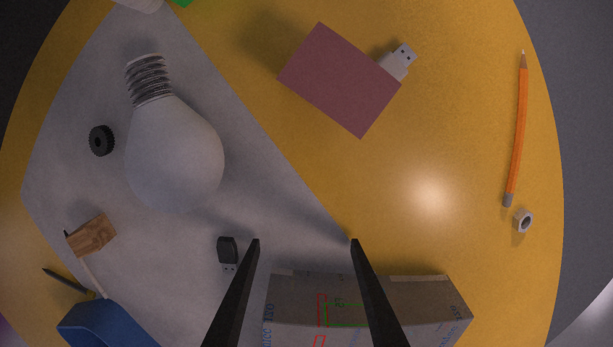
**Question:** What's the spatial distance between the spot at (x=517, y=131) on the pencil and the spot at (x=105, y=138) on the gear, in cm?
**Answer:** 30.6 cm

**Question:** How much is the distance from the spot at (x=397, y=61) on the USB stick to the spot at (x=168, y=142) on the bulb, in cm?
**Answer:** 12.8 cm

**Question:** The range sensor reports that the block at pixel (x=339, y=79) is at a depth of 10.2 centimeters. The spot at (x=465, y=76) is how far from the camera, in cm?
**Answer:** 14 cm

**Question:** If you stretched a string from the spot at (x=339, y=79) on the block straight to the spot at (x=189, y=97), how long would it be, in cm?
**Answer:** 9.9 cm

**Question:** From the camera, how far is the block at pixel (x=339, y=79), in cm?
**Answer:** 10.2 cm

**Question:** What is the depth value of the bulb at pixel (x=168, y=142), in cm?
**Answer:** 10.3 cm

